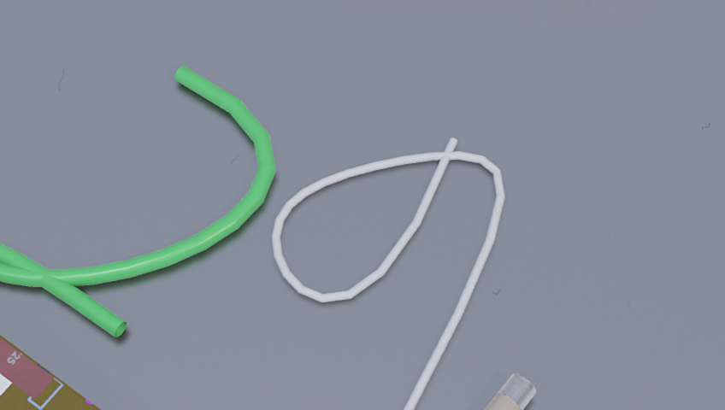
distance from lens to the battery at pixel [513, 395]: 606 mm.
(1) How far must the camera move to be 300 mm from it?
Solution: 306 mm
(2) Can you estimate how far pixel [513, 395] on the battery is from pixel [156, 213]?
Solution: Approx. 183 mm
